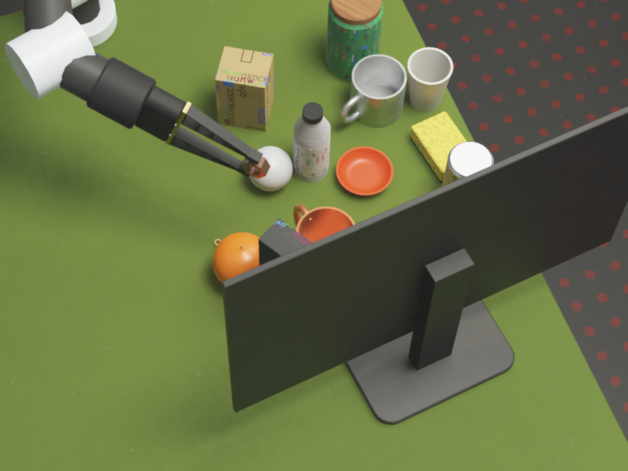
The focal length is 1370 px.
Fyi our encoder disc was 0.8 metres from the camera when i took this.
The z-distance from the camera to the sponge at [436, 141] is 2.06 metres.
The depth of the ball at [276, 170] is 2 metres.
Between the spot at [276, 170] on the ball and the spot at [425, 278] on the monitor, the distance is 0.39 metres.
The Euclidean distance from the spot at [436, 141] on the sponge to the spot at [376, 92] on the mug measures 0.14 metres.
